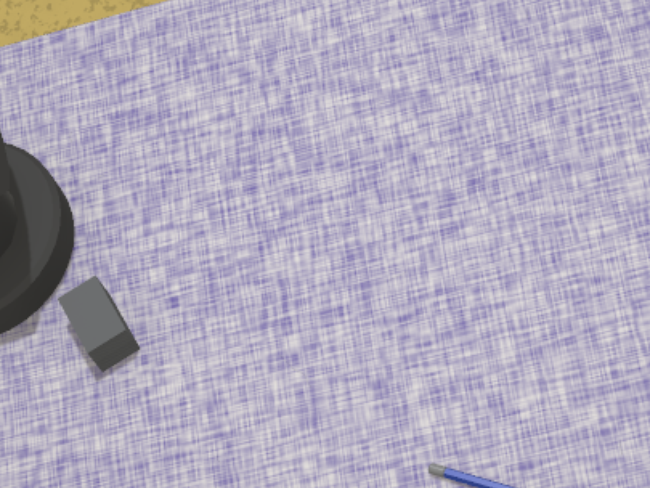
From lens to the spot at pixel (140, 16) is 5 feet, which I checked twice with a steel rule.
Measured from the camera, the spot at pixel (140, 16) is 5 feet away.
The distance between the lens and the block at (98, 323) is 4.6 feet.
